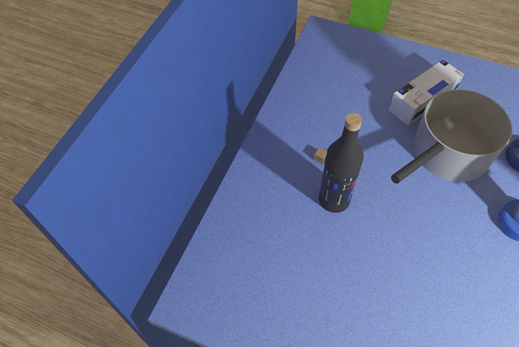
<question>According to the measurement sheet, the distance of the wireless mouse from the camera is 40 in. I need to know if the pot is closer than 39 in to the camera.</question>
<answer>No.</answer>
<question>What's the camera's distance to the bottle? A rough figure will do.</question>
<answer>~37 in.</answer>
